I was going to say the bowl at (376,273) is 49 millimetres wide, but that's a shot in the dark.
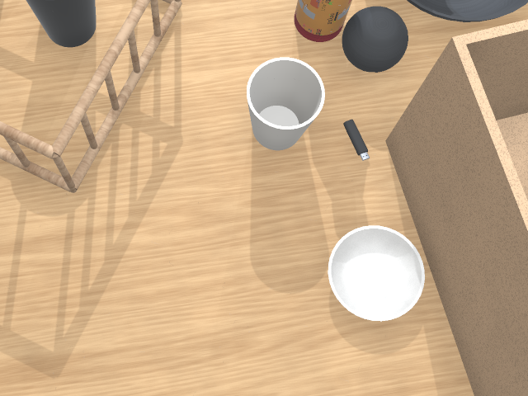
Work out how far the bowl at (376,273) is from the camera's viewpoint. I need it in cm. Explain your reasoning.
Actual span: about 9.2 cm
Edges: (328, 273), (424, 273)
Span in pixels = 424 - 328 = 96 px
Focal length: about 770 px
Distance from the camera = focal length * actual span / span in pixels = 770 * 9.2 / 96 = 73.8 cm
